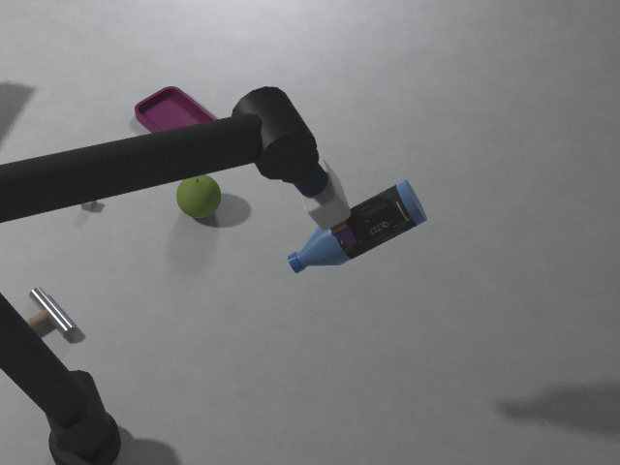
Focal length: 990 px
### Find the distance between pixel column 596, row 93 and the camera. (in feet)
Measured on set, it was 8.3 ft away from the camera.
8.3 ft

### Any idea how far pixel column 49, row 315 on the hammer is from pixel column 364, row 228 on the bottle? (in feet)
2.4 ft

